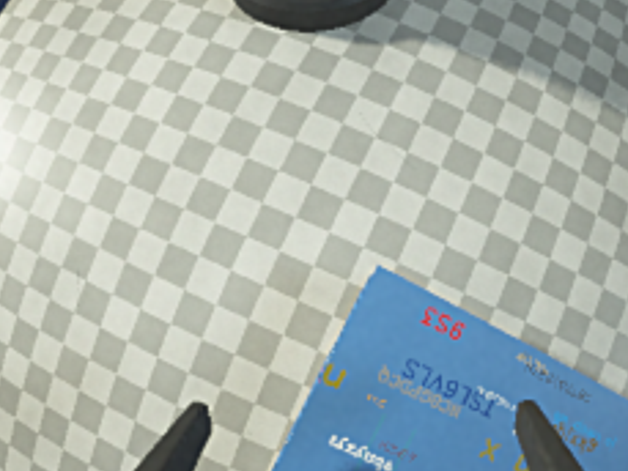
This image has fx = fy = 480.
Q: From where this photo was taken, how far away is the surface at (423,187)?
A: 20 centimeters.
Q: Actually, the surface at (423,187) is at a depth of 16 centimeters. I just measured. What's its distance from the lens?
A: 16 centimeters.
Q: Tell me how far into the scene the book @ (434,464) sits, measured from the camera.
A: 11.7 centimeters.
